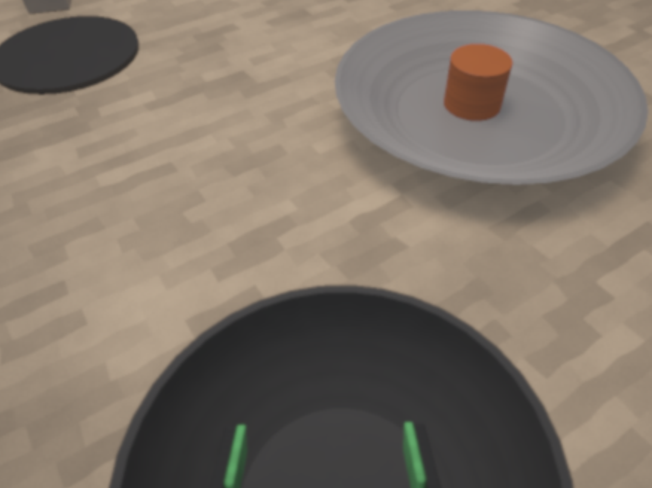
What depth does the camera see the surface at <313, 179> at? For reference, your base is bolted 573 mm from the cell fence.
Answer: 266 mm
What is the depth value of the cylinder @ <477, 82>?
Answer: 270 mm
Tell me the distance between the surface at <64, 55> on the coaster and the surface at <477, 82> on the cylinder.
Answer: 255 mm
